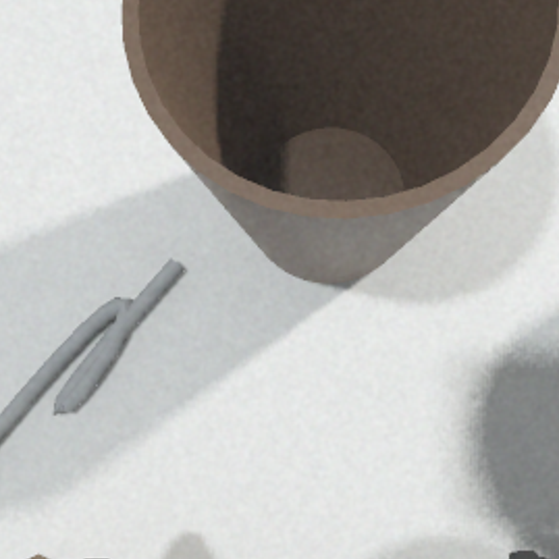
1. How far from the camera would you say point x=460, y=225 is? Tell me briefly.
Roughly 189 mm.
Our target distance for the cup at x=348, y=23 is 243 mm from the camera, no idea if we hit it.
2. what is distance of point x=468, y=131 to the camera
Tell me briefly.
Looks like 137 mm.
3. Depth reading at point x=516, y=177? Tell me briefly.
Close to 192 mm.
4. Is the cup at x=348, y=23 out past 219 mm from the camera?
no
